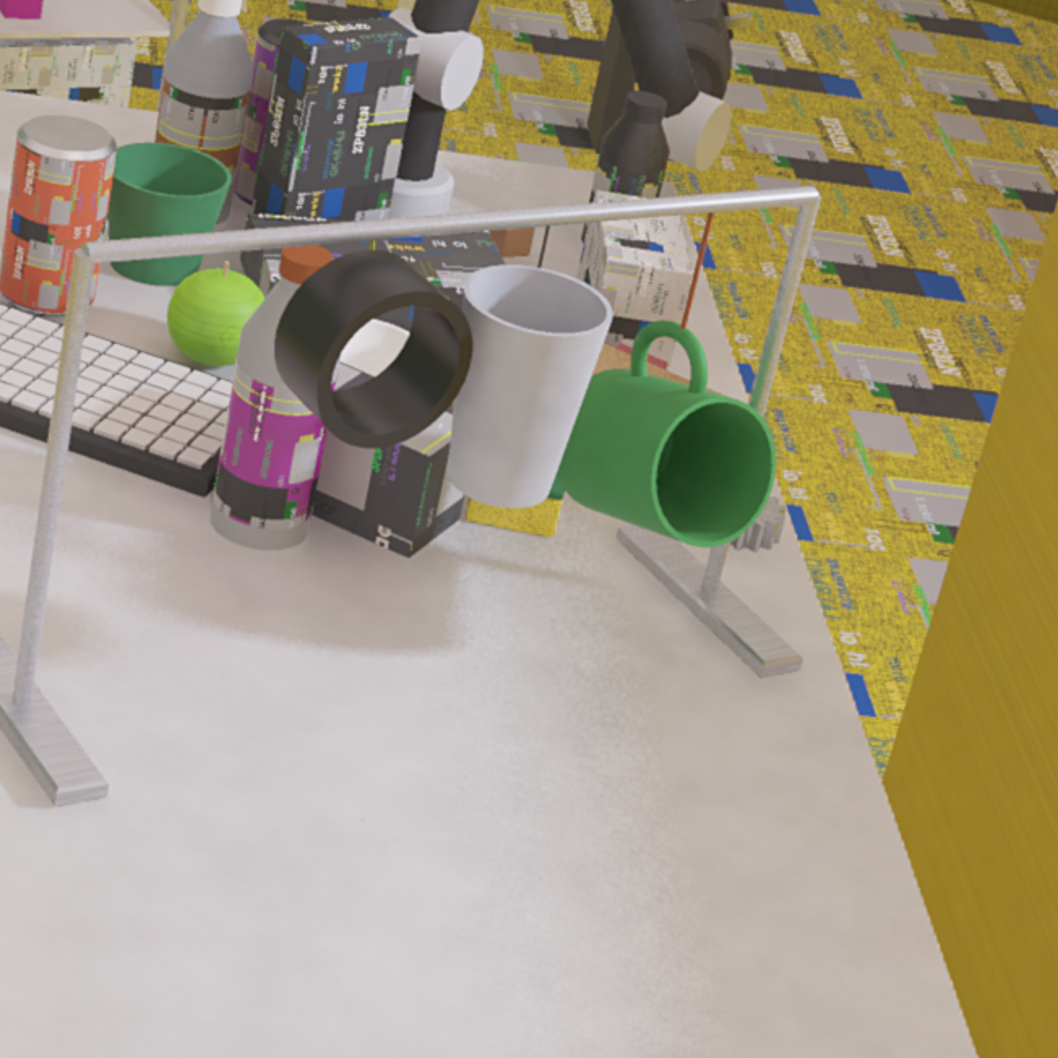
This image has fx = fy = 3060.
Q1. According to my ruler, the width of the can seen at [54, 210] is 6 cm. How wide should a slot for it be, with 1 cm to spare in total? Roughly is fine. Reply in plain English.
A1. That comes to 7 cm.

